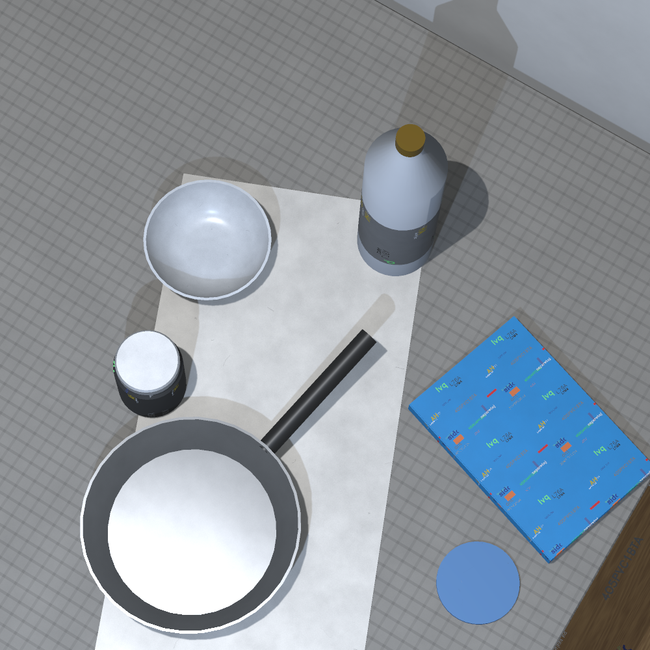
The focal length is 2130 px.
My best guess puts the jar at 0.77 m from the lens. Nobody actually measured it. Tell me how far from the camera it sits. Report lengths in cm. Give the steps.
Actual size ≈ 7.5 cm
Endpoints: (116, 381), (183, 366)
Size in pixels = √((183 - 116)² + (381 - 366)²) = 69 px
Depth = focal length · actual size / size in pixels = 2130 · 7.5 / 69 = 231.5 cm
